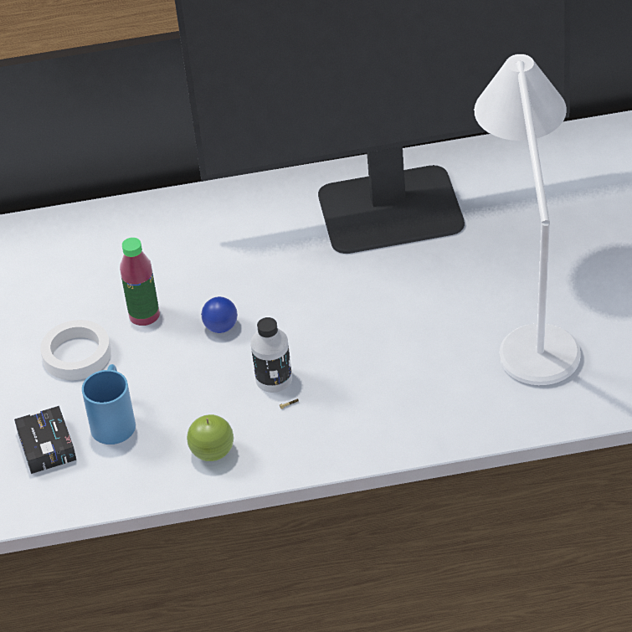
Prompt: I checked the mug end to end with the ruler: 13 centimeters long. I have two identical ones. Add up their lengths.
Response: 26 centimeters

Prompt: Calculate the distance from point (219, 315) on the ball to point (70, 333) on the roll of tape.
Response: 29 centimeters

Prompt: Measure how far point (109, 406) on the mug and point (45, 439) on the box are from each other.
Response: 14 centimeters

